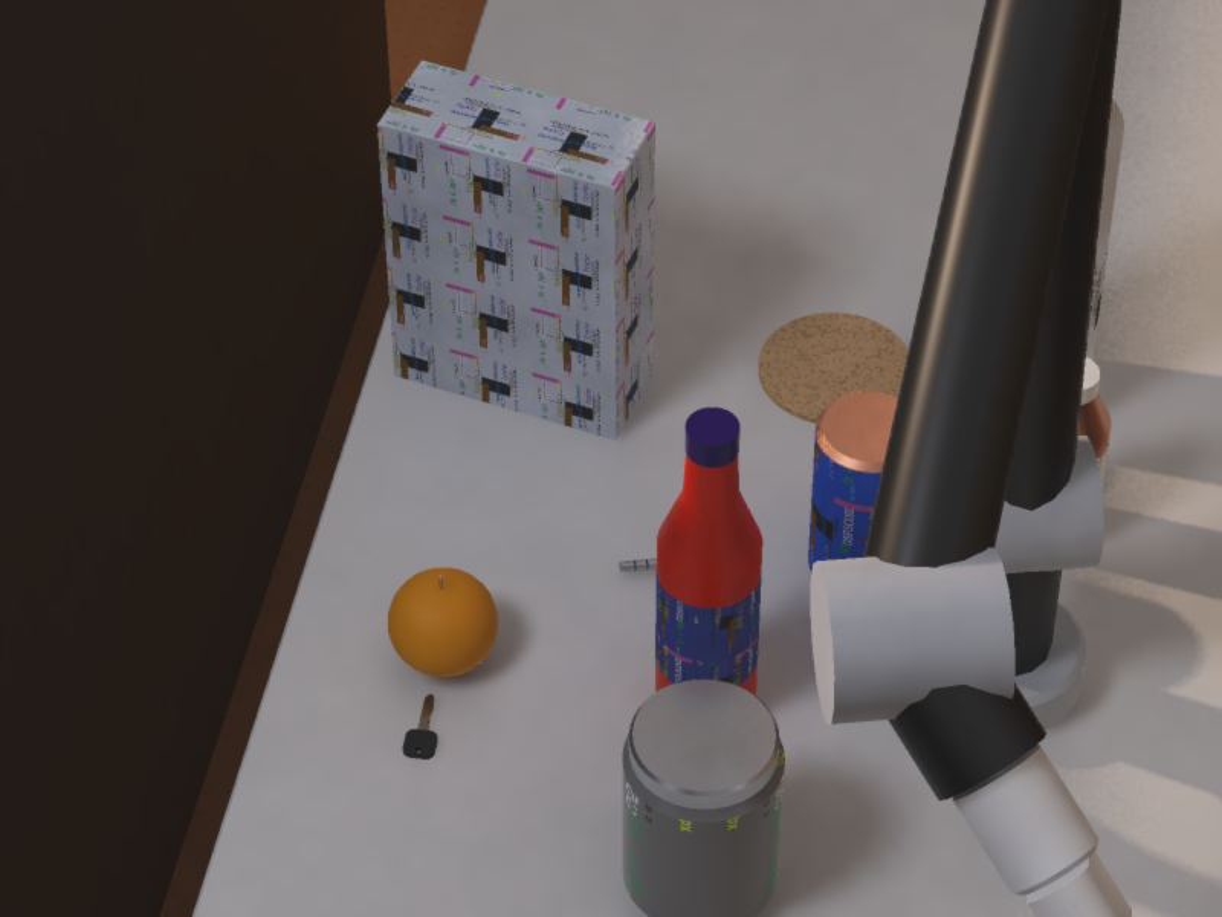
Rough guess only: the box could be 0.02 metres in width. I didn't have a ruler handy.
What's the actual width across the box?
0.17 metres

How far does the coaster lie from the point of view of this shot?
2.25 metres

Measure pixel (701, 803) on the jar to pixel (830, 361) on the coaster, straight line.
0.47 metres

